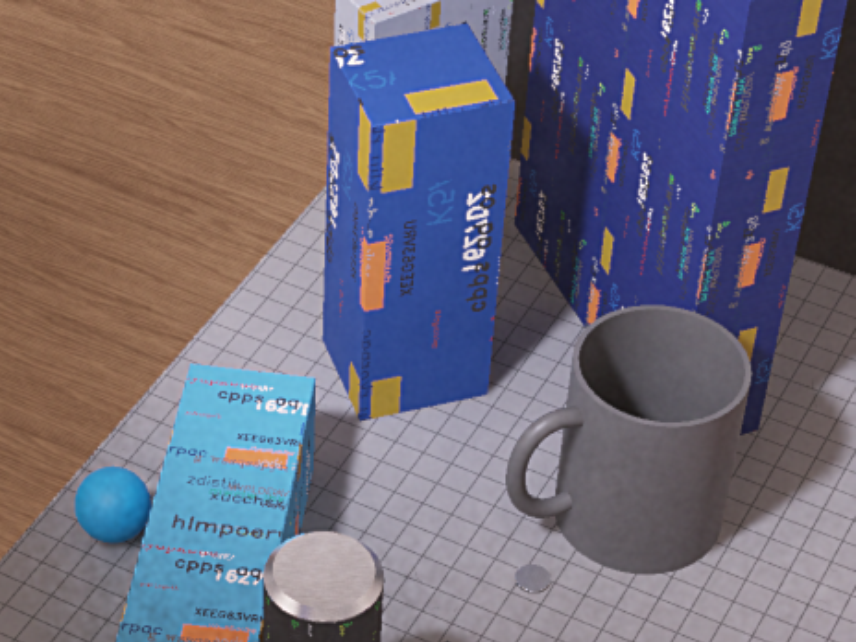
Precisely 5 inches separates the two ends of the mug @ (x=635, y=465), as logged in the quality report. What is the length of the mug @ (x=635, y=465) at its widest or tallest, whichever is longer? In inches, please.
5 inches
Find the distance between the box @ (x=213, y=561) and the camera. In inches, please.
42.4 inches
